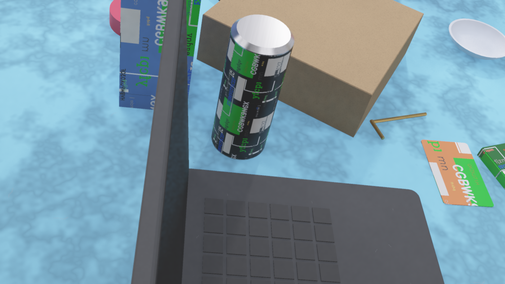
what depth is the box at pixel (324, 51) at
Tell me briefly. Looks like 59.1 cm.
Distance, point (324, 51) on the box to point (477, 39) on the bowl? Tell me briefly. It comes to 29.3 cm.
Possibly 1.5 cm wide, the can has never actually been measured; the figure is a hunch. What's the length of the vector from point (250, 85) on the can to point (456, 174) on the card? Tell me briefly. Looks like 25 cm.
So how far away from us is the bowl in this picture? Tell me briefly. Estimated at 77.1 cm.
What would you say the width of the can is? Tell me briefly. Around 5.1 cm, I'd say.
